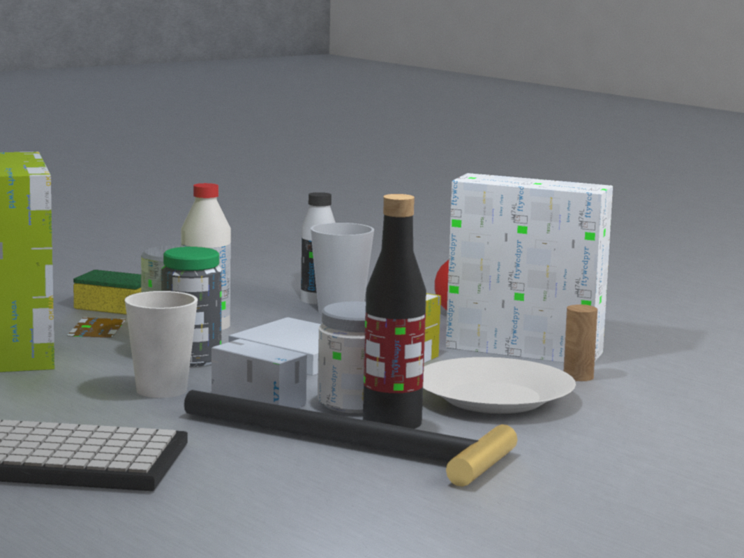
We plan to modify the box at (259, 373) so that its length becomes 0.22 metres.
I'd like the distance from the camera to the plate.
1.76 metres

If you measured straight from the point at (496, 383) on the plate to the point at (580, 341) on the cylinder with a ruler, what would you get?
0.11 metres

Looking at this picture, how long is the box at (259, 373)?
0.1 metres

